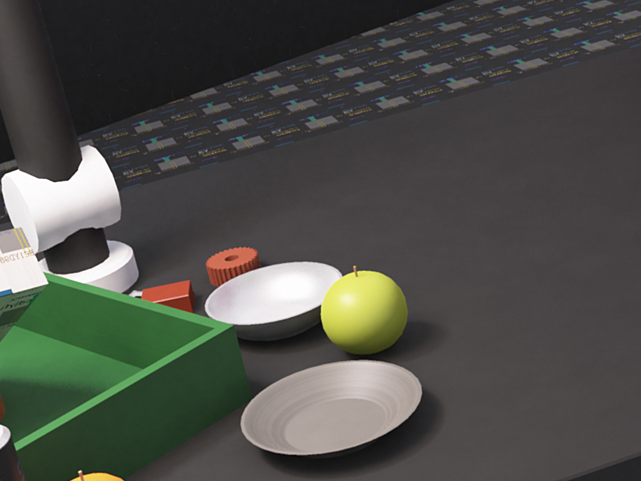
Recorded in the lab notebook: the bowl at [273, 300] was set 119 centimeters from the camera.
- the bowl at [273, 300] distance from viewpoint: 119 centimeters
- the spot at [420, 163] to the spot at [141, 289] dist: 34 centimeters
